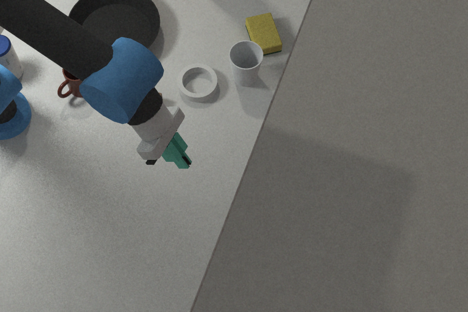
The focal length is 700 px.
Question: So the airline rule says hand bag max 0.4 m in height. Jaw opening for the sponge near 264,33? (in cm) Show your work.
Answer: Depth ≈ 179.7 cm
Edge pixels: (250, 39), (277, 29)
Span in pixels = √((277 − 250)² + (39 − 29)²) = 29 px
Real span = depth × span in pixels / focal length = 179.7 × 29 / 700 = 7.4 cm
